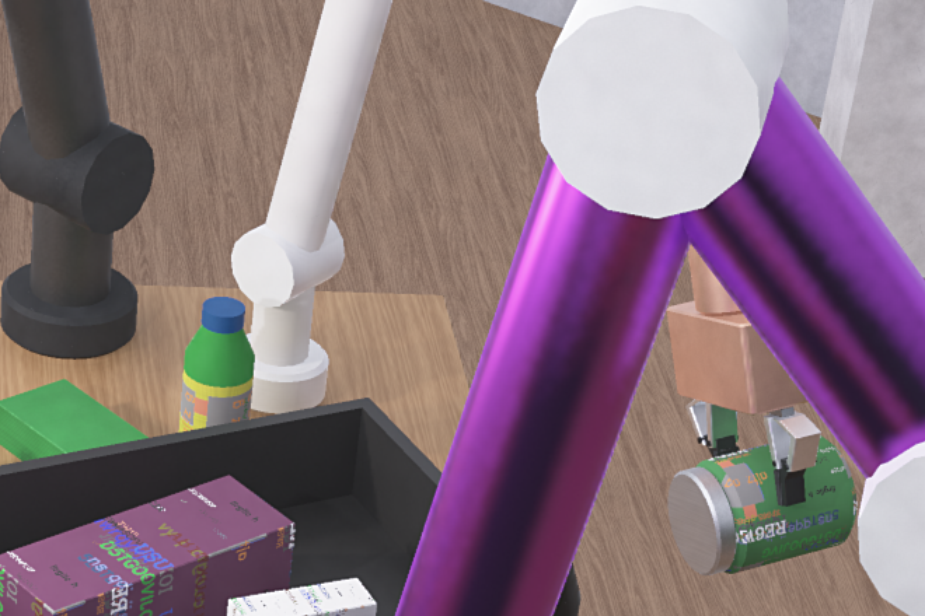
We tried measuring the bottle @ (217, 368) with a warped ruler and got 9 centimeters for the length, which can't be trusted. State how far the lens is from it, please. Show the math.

Actual size ≈ 9.0 cm
Edges: (214, 424), (224, 297)
Apparent size = sqrt((224 - 214)^2 + (424 - 297)^2) = 127 px
Focal length ≈ 2980 px
Depth = focal length * actual size / apparent size = 2980 * 9.0 / 127 = 211.2 cm
